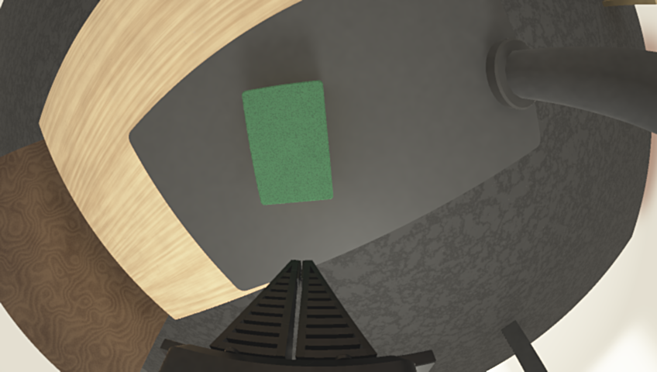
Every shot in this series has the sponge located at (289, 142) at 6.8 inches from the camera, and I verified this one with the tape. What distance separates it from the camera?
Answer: 6.8 inches from the camera.
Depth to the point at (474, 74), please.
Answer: 7.3 inches.
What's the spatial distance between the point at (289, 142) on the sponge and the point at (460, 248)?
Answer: Straight line: 48.3 inches.
